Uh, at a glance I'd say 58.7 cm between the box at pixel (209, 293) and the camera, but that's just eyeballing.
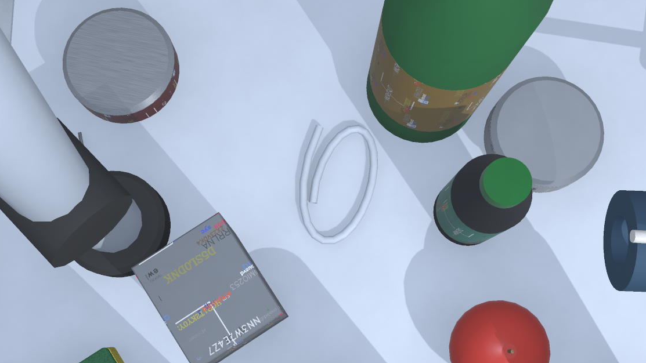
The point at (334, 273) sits 68.5 cm from the camera.
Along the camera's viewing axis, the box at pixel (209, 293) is 55.1 cm out.
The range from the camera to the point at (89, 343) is 67.4 cm.
